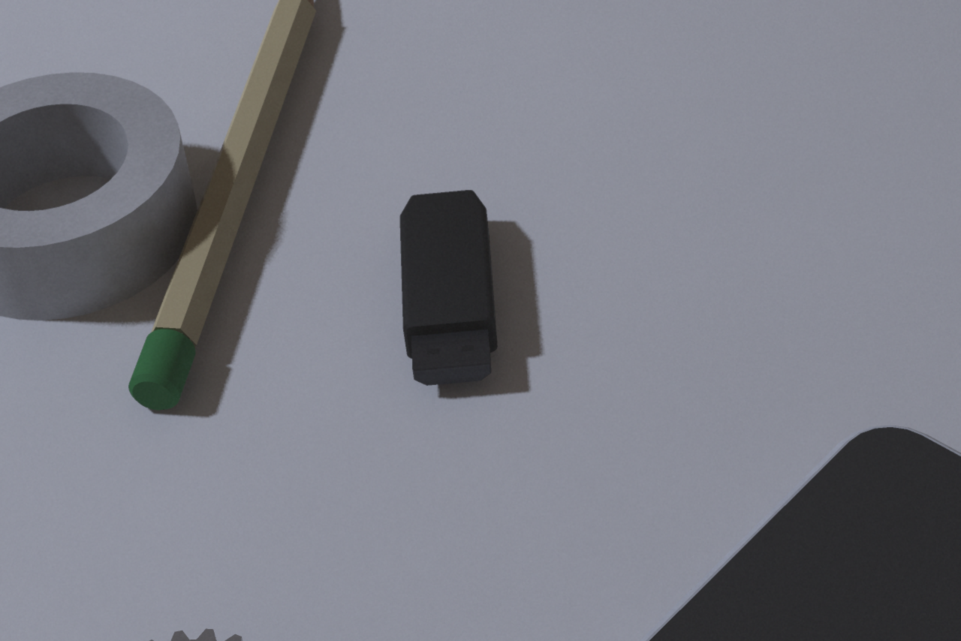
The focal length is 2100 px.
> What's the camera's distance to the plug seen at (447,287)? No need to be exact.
It's 15 inches away.
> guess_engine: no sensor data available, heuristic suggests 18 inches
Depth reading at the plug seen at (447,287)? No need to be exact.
Depth: 15 inches.
